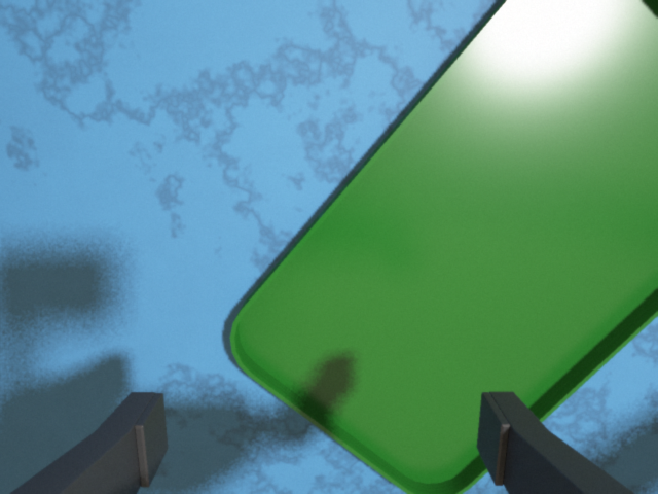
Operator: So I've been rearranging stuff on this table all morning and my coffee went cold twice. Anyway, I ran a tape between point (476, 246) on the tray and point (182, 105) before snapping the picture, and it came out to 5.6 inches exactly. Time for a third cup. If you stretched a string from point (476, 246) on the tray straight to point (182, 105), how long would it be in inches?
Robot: A straight line from point (476, 246) on the tray to point (182, 105) would be 5.6 inches long.
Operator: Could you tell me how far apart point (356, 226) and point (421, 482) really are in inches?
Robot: In the real scene, point (356, 226) and point (421, 482) are separated by 5.4 inches, point to point.
